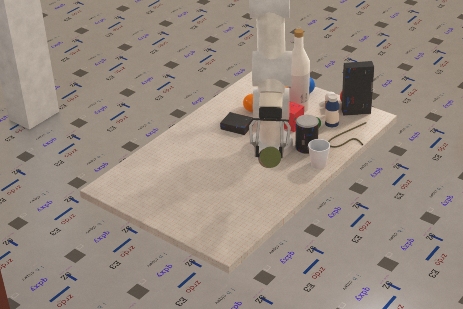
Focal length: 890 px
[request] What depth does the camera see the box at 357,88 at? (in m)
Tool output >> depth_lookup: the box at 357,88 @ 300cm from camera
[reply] 3 metres.
